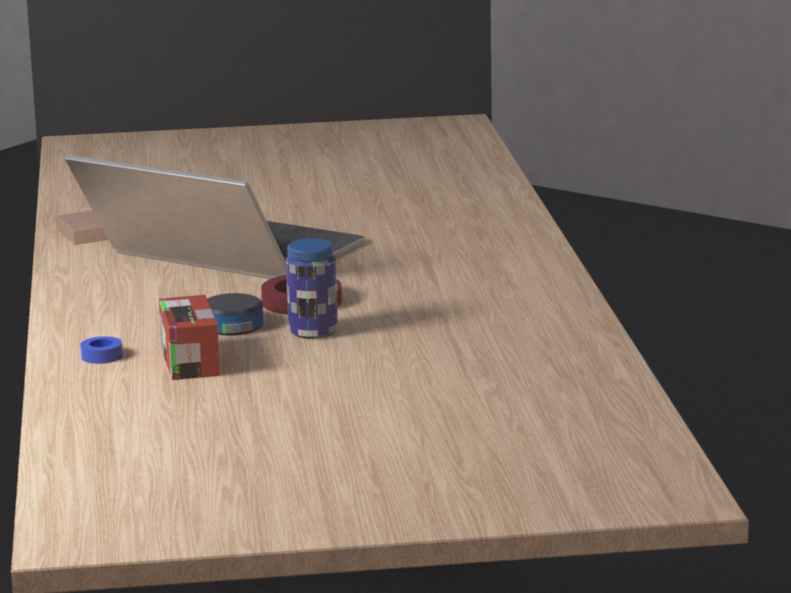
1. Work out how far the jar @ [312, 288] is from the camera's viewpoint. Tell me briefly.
3.2 metres from the camera.
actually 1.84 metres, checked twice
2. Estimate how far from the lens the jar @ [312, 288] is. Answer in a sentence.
That's given as 1.84 metres.
